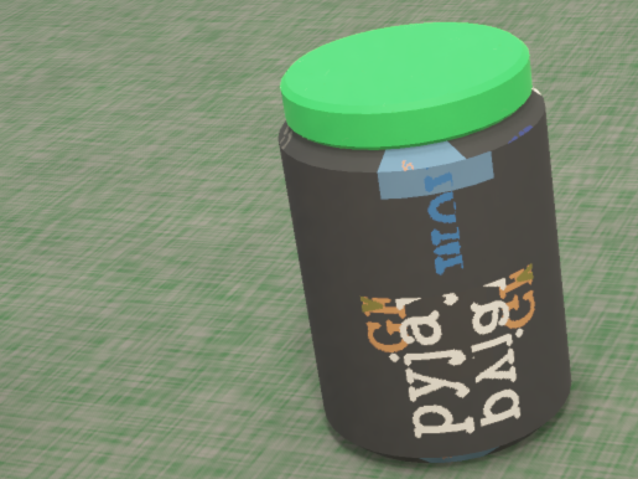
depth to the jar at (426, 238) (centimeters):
50.7
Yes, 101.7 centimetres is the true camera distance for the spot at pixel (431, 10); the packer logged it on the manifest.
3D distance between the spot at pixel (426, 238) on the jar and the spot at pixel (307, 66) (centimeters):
7.6
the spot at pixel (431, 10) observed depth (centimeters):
101.7
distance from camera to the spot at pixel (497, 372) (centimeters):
53
